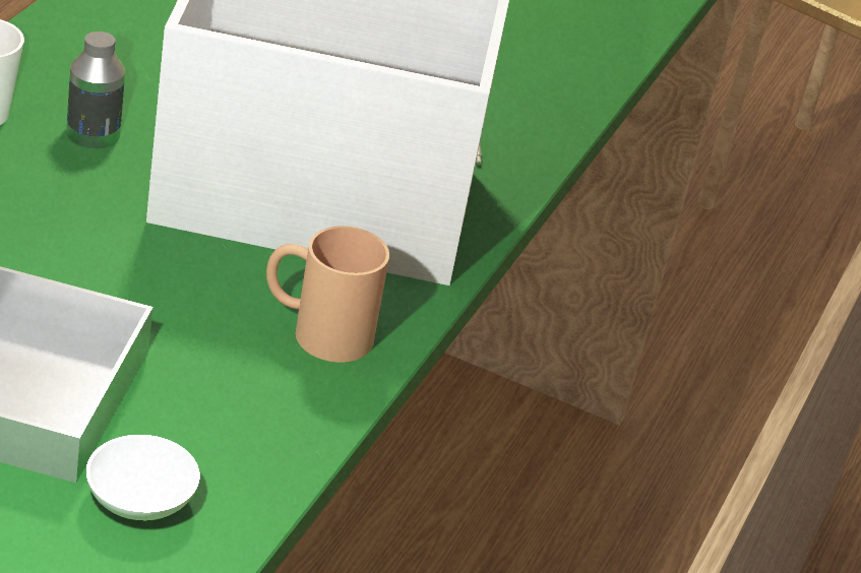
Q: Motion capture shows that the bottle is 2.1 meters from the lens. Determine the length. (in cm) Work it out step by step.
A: Depth = 210.0 cm (from the question)
Endpoints: (92, 148), (100, 31)
Apparent size = √((100 − 92)² + (148 − 31)²) = 117 px
Focal length ≈ 2070 px
Physical size = depth × apparent size / focal length = 210.0 × 117 / 2070 = 11.9 cm
